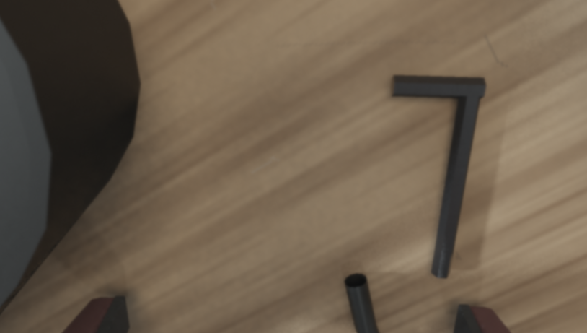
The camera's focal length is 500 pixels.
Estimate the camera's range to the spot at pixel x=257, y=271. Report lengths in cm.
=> 10.7
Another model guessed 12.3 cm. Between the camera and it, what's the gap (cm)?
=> 10.7
